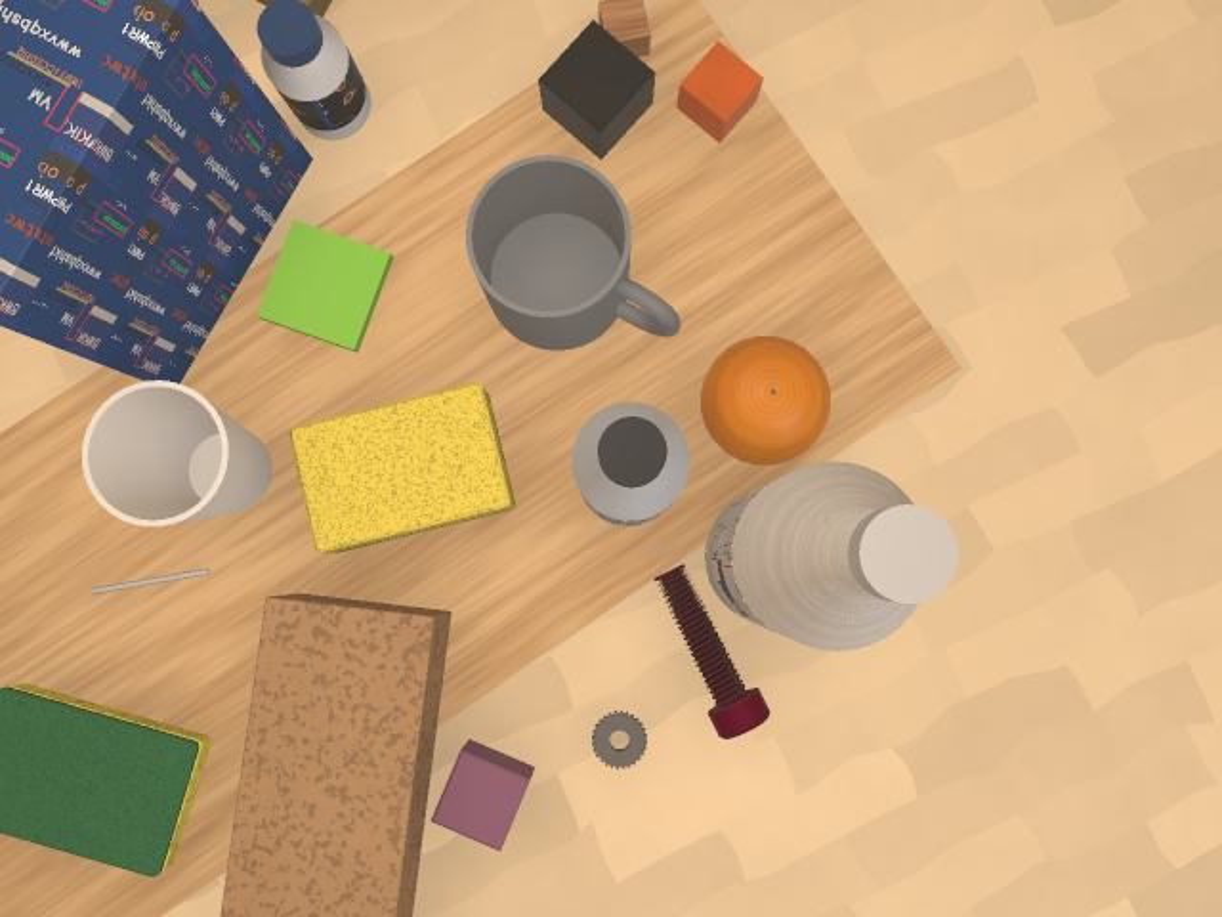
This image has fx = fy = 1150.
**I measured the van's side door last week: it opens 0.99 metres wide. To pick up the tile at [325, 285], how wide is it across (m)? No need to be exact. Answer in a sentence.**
For the tile at [325, 285], the width is 0.06 metres.

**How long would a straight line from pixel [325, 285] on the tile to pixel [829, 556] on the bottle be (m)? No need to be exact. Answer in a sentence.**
The vector from pixel [325, 285] on the tile to pixel [829, 556] on the bottle has a length of 0.37 metres.

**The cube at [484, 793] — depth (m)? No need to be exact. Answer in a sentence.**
Along the camera's viewing axis, the cube at [484, 793] is 0.6 metres out.

